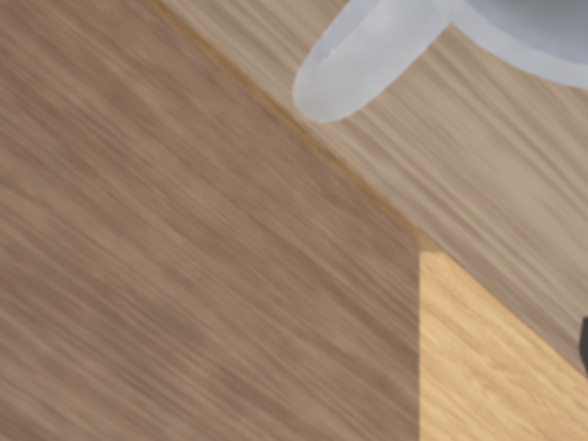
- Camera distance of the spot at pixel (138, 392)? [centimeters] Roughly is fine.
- about 57cm
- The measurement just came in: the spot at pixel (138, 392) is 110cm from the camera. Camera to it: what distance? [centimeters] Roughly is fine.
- 110cm
